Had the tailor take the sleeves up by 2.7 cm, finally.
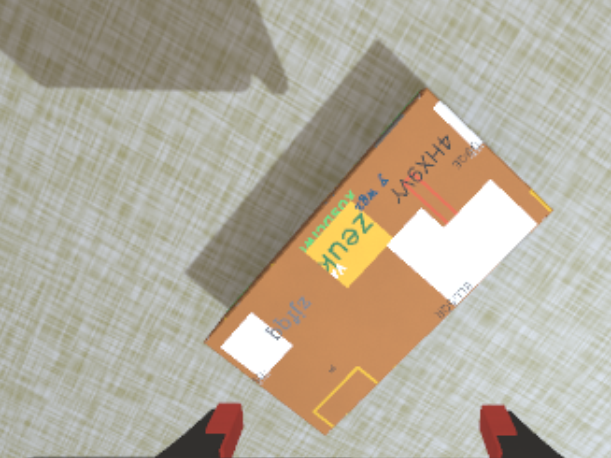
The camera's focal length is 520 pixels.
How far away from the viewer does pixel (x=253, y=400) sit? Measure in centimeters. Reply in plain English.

About 28.2 centimetres from the camera.

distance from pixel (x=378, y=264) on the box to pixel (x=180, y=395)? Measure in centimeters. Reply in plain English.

Looks like 14.4 centimetres.

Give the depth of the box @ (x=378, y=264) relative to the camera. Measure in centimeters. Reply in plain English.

Approximately 21.4 centimetres.

